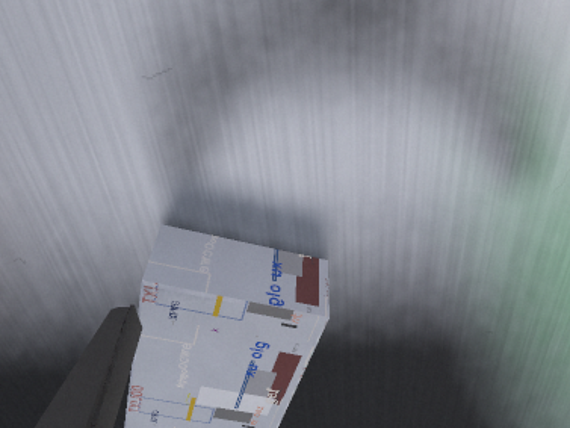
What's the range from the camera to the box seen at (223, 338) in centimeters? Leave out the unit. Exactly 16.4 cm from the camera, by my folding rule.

16.4

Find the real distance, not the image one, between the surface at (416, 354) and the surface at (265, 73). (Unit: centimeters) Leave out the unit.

12.6

